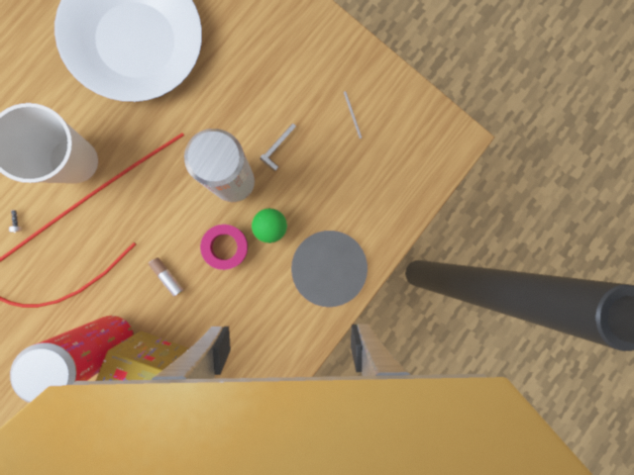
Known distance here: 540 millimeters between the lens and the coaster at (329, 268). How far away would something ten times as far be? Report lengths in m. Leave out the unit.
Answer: 5.4
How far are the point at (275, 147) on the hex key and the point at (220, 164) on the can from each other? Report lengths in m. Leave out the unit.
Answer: 0.165
